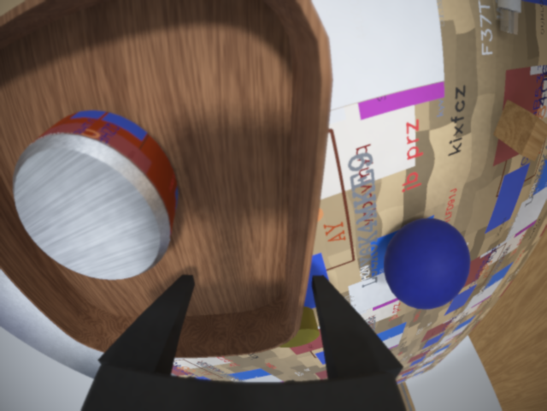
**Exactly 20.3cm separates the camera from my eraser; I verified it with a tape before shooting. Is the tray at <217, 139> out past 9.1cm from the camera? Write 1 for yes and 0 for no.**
1

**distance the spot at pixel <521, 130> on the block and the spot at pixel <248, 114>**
18.1cm.

